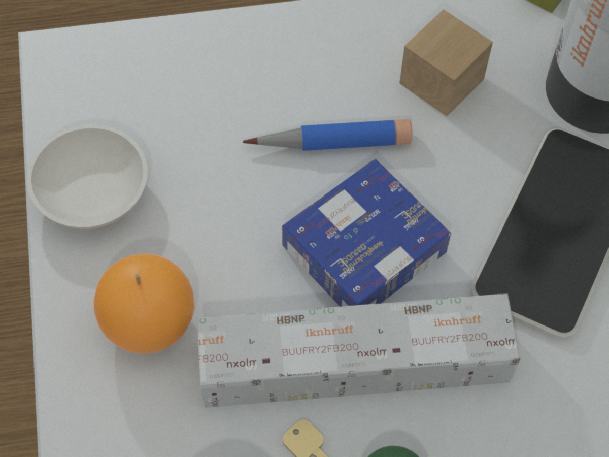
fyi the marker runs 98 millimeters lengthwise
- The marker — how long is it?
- 98 millimeters.
